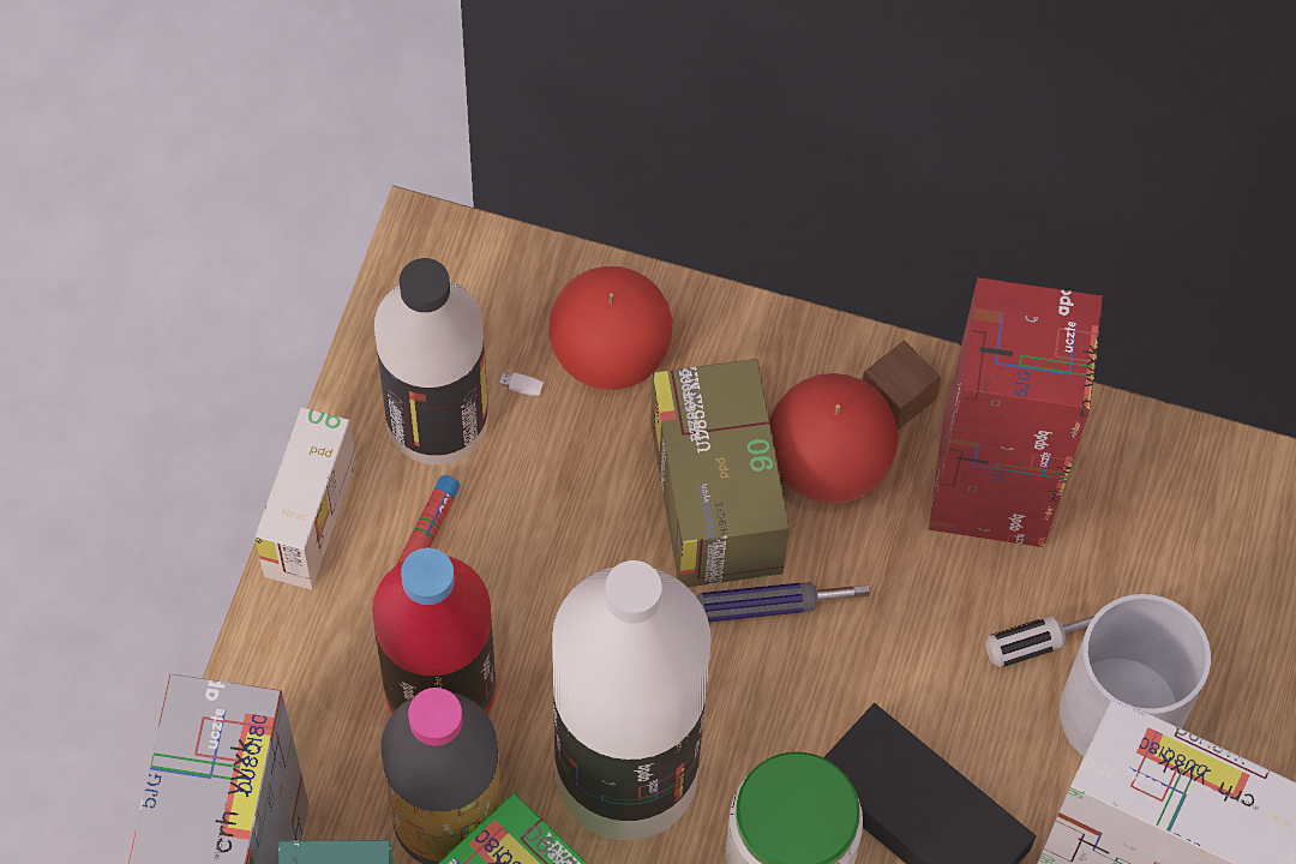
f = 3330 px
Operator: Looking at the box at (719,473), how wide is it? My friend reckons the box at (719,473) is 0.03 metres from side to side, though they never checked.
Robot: 0.07 metres
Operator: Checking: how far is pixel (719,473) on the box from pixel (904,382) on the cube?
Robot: 0.15 metres
